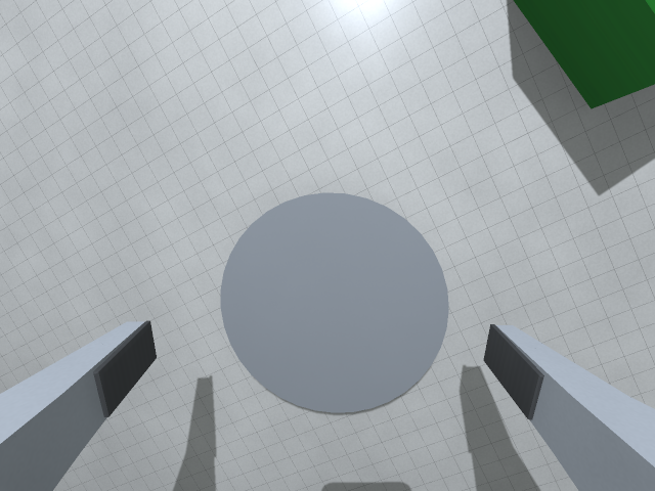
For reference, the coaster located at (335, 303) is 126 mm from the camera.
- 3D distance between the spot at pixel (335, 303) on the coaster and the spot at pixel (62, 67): 149 mm
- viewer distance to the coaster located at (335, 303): 126 mm
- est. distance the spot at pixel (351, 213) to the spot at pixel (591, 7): 89 mm
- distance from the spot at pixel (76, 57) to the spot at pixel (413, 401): 201 mm
